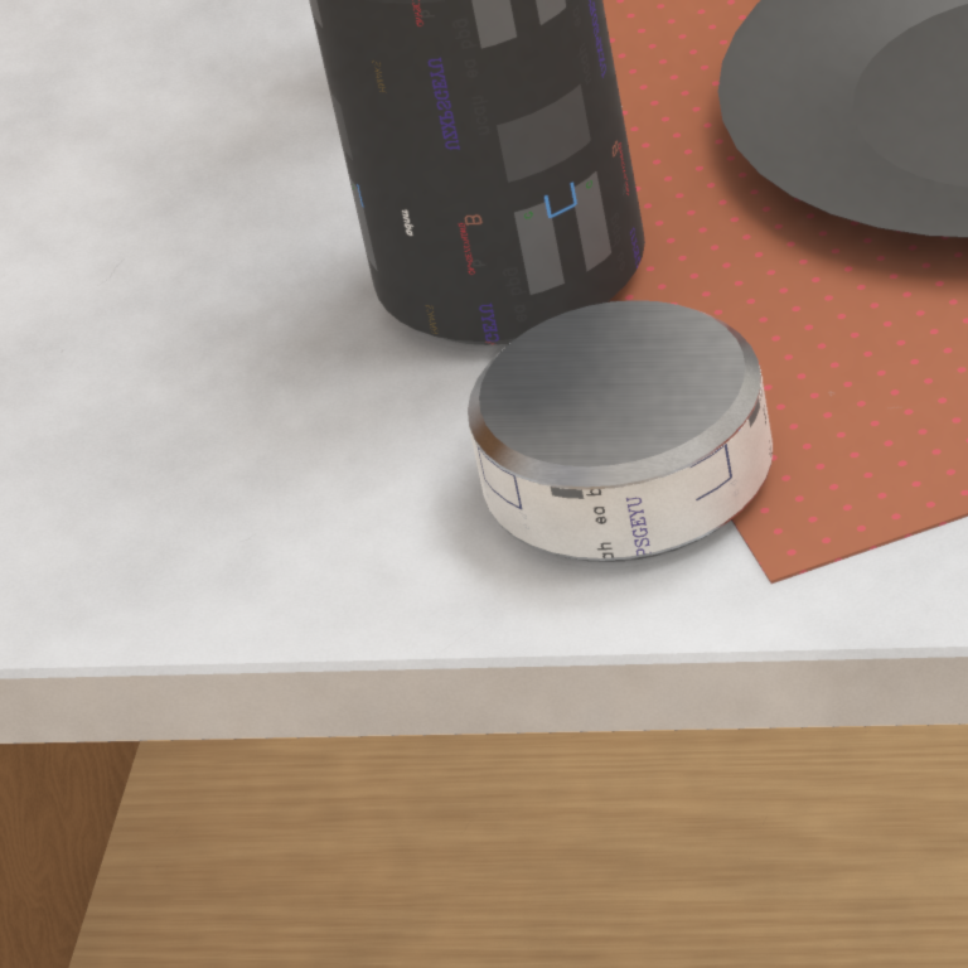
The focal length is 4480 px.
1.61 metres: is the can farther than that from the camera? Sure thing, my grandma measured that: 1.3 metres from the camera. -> no
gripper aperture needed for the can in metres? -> 0.09
